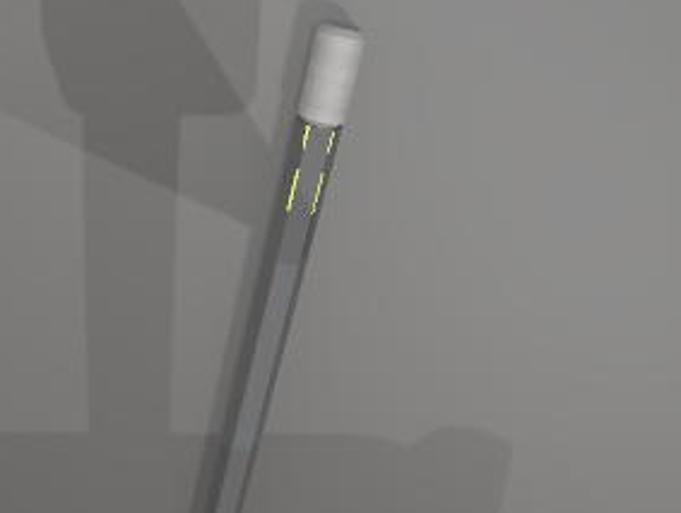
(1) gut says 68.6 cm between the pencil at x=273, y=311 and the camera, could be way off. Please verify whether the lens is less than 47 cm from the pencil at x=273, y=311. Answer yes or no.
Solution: Yes
